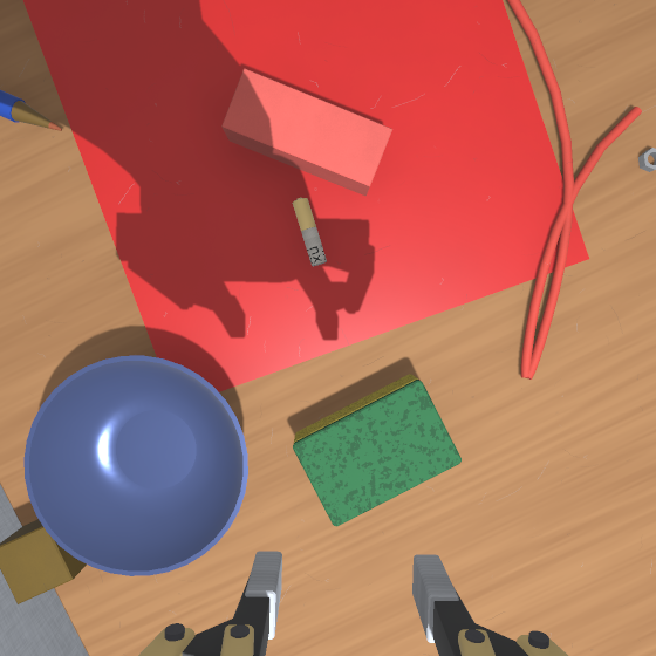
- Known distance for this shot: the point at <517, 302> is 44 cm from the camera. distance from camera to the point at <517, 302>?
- 44 cm
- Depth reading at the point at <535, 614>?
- around 45 cm
